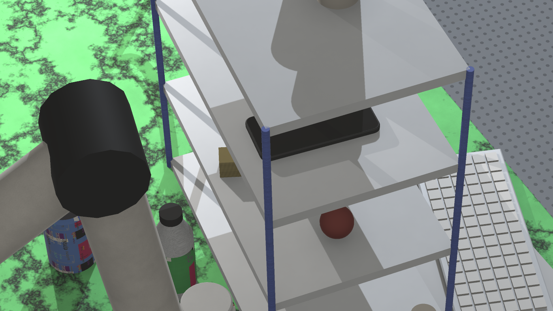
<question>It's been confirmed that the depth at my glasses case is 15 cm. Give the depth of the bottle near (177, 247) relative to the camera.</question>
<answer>212 cm</answer>
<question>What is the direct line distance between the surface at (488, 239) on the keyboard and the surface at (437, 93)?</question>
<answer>31 cm</answer>
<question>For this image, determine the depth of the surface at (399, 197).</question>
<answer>209 cm</answer>
